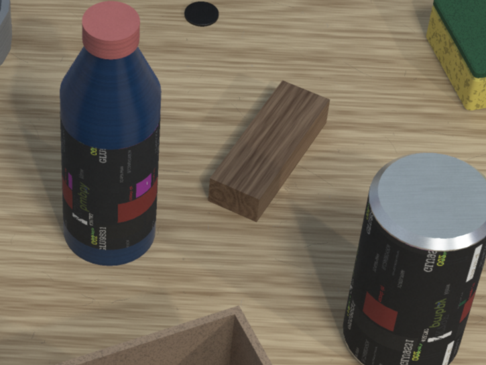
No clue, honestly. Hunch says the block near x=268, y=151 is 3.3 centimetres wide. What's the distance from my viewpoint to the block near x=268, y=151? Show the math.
Real size ≈ 3.8 cm
Endpoints: (243, 132), (294, 168)
Size in the image = √((294 − 243)² + (168 − 132)²) = 62 px
Focal length ≈ 1620 px
Distance = focal length × real size / size in the image = 1620 × 3.8 / 62 = 99.3 cm
